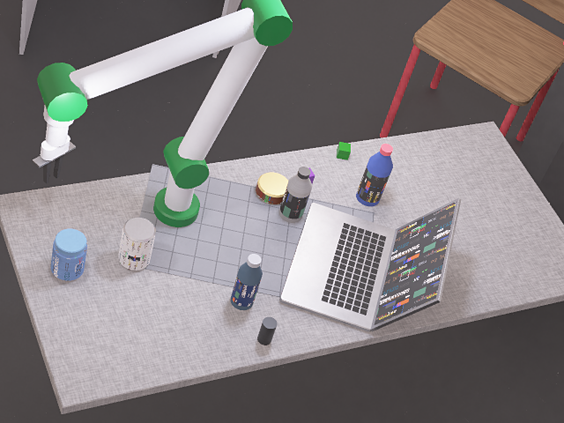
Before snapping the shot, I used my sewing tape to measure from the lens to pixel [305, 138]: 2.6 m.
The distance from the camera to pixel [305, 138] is 2.6 m.
